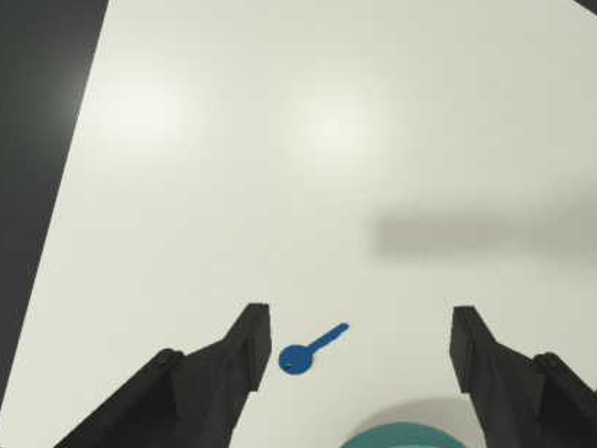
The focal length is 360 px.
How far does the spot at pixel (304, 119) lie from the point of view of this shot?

18.9 centimetres

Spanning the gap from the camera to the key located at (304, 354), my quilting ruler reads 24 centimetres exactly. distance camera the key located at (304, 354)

24 centimetres

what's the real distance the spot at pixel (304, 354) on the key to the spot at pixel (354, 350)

3.2 centimetres

